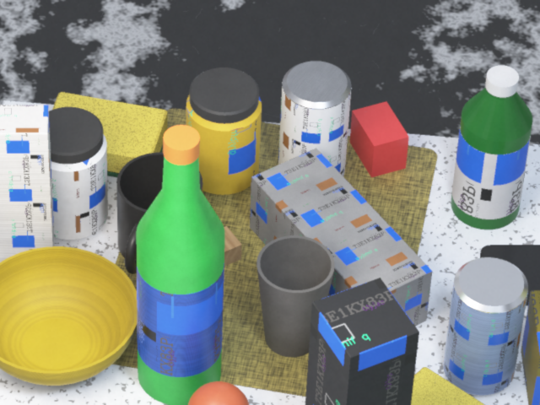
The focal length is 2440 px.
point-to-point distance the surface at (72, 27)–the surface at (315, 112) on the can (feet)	5
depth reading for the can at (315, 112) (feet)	8
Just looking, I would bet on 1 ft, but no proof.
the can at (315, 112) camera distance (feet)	8
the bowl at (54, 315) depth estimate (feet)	7
